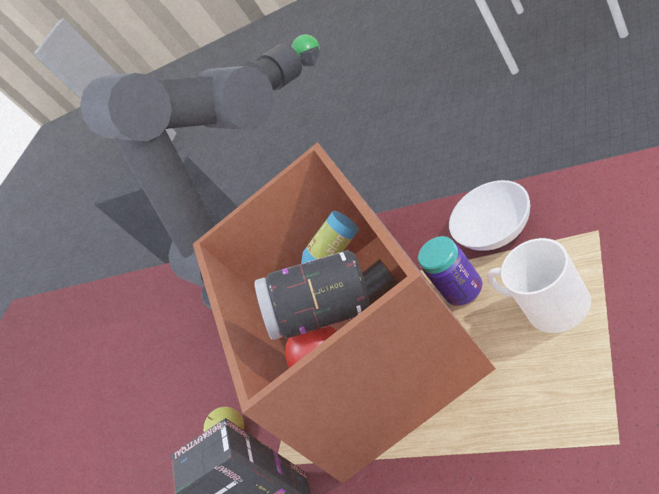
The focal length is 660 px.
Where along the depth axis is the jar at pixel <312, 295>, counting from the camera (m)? Approx. 0.801 m.
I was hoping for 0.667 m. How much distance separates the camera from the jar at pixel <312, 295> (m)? Approx. 0.801 m.
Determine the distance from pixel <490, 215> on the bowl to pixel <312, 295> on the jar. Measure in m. Approx. 0.379 m.
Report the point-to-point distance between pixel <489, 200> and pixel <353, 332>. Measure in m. Approx. 0.407 m.
